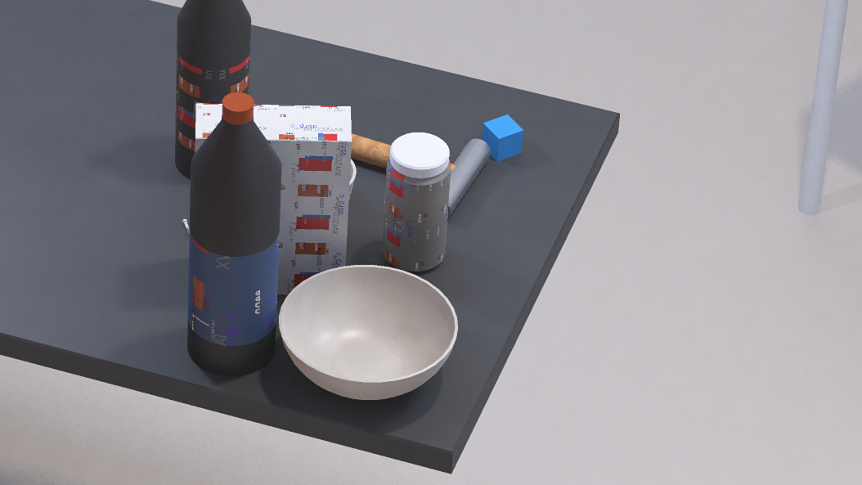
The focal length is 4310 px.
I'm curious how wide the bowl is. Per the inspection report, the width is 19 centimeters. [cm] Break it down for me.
Actual size = 19.0 cm (as stated)
So the width is 19.0 cm.
